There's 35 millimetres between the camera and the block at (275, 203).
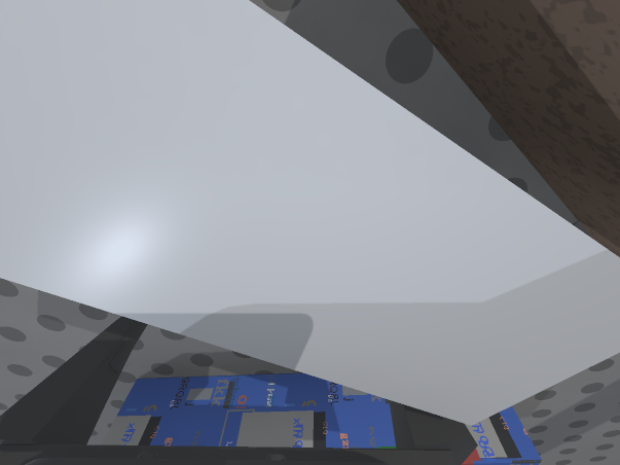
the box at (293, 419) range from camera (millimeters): 154
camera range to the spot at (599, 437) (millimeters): 225
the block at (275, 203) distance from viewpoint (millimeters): 35
